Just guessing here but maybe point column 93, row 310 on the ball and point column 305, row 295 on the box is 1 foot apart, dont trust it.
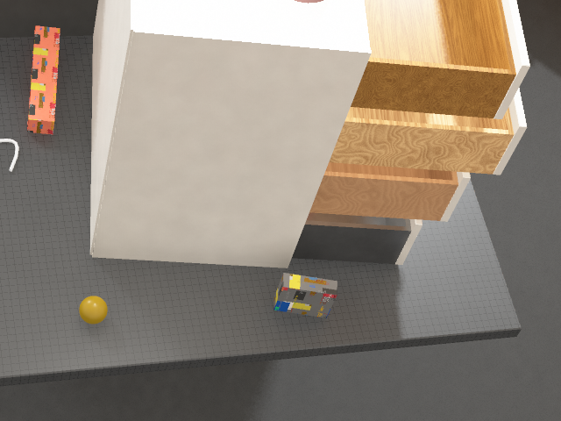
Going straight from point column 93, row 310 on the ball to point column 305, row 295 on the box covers 1.1 feet.
